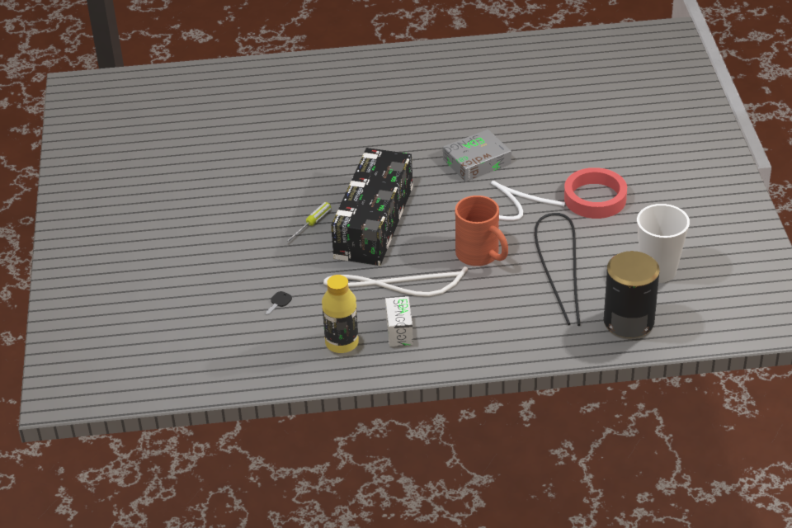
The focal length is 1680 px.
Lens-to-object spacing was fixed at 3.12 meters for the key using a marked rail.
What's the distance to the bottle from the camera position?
2.96 meters
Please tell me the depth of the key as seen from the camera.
3.12 meters
